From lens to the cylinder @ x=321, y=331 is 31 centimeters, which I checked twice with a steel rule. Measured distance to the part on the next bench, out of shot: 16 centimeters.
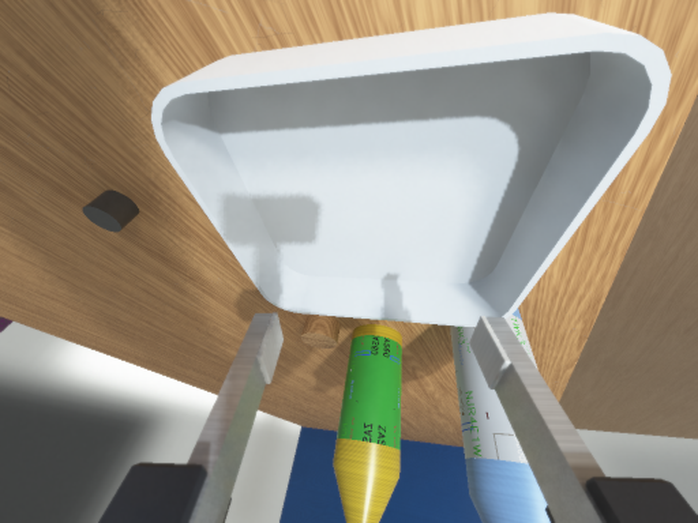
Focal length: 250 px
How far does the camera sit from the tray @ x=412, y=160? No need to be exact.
That's 15 centimeters.
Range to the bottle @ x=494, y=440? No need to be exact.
The camera is 18 centimeters from the bottle @ x=494, y=440.
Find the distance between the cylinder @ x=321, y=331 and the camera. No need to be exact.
I'll go with the given 31 centimeters.
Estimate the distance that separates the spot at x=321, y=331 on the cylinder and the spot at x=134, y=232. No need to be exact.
It comes to 22 centimeters.
